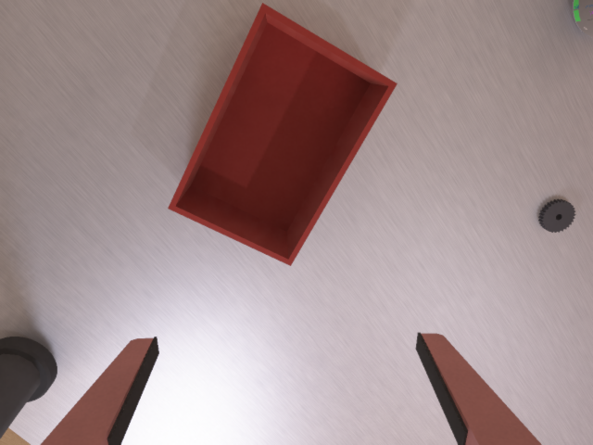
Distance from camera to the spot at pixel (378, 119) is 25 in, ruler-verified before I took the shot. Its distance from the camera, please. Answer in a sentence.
Measured from the camera, the spot at pixel (378, 119) is 25 in away.
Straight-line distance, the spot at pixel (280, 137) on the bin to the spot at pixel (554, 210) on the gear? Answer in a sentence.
The spot at pixel (280, 137) on the bin and the spot at pixel (554, 210) on the gear are 18.1 in apart.
